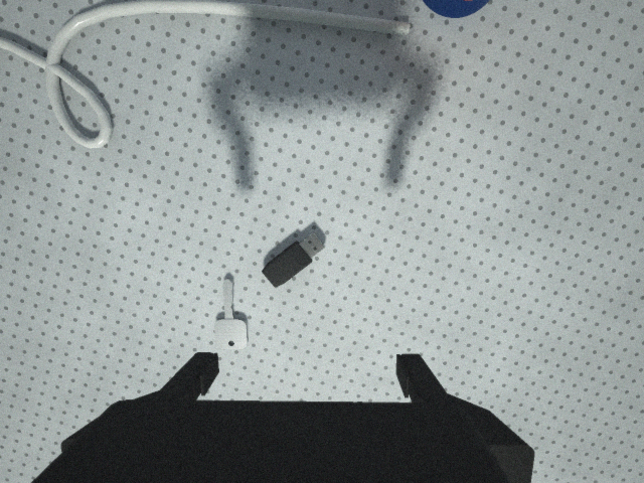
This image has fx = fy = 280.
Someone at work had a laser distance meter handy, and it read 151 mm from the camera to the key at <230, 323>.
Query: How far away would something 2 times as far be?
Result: Going by the figure you gave, it's 302 mm.
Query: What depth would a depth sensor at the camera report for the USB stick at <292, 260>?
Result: Depth: 142 mm.
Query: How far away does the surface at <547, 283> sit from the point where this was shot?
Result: 149 mm.
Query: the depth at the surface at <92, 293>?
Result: Depth: 152 mm.
